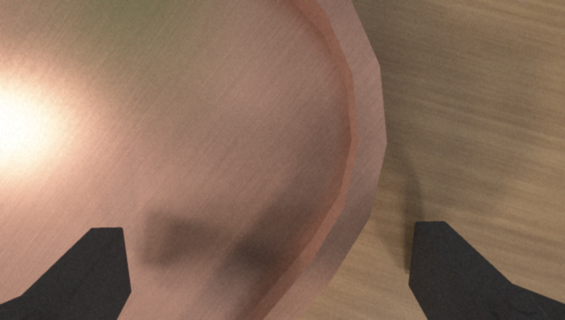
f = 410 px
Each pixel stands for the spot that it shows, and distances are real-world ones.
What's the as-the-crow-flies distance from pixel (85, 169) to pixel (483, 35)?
12.1 centimeters
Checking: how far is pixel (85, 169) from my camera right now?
12.2 centimeters
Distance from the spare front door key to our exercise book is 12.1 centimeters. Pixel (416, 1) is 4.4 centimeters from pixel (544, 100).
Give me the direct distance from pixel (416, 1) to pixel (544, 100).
4.4 centimeters
